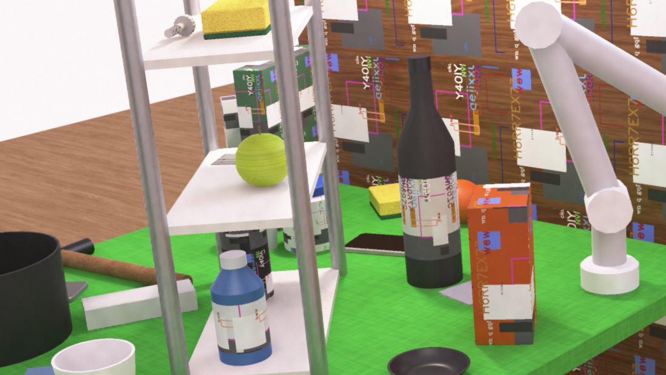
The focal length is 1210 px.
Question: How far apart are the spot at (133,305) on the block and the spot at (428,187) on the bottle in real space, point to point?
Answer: The distance from the spot at (133,305) on the block to the spot at (428,187) on the bottle is 1.4 ft.

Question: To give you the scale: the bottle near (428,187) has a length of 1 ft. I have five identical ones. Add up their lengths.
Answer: Going by the figure you gave, it's 5 ft.

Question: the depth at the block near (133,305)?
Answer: Measured from the camera, the block near (133,305) is 5.1 ft away.

